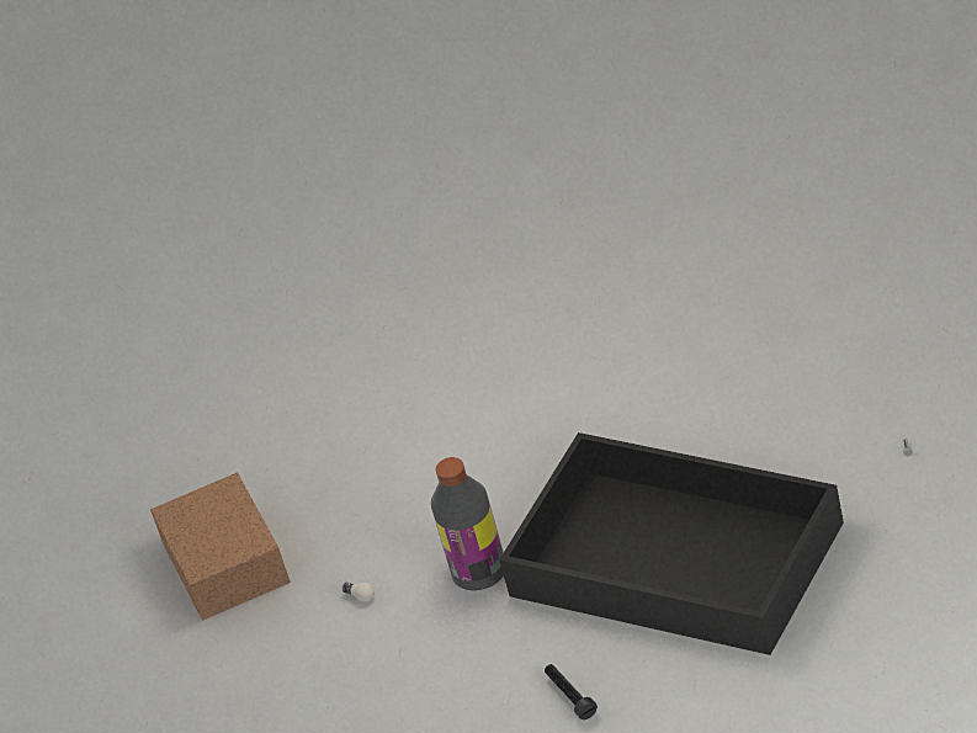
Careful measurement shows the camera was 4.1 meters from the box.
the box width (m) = 0.1
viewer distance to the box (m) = 4.1
